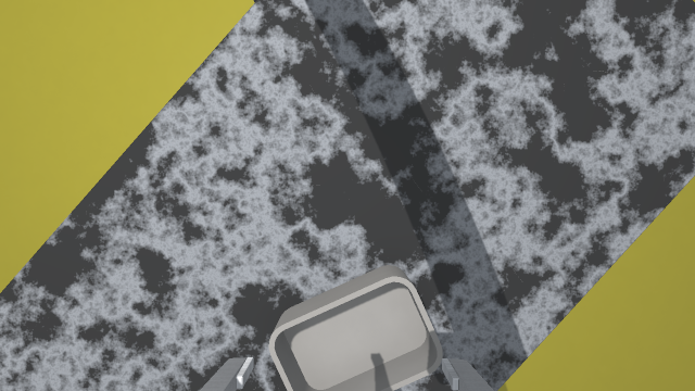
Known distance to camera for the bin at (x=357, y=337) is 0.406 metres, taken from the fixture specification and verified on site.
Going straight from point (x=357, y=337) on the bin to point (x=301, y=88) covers 0.297 metres.
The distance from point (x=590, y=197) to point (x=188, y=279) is 0.48 metres.
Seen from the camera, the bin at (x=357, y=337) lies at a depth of 0.406 metres.
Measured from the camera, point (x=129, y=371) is 0.409 metres away.
